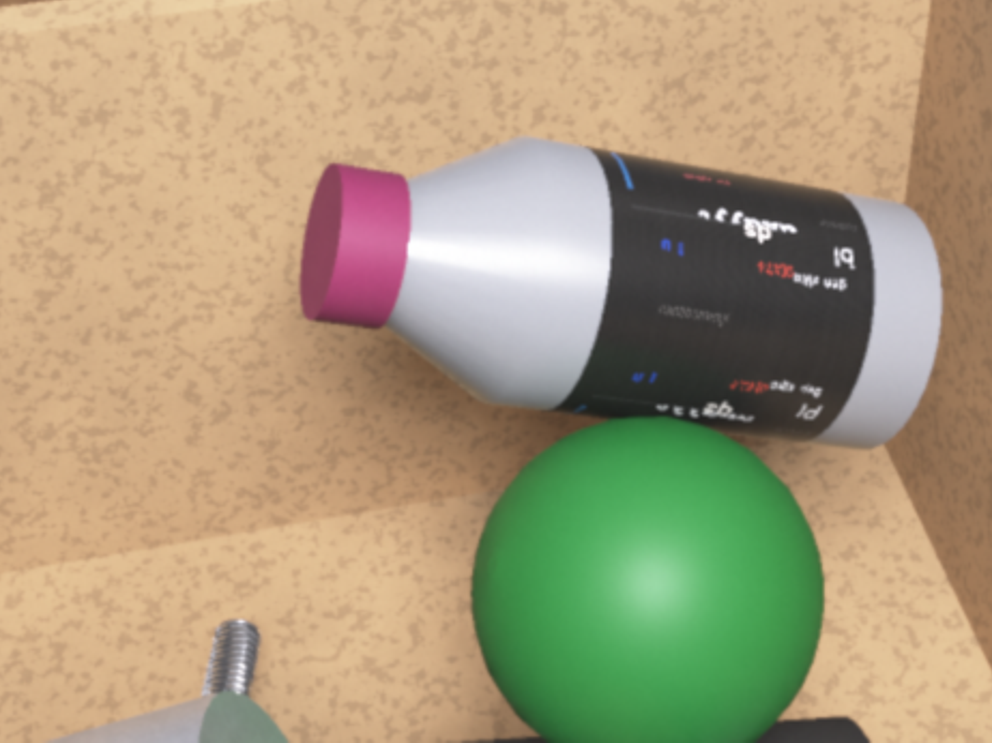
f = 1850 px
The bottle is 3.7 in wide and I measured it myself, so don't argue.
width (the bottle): 3.7 in
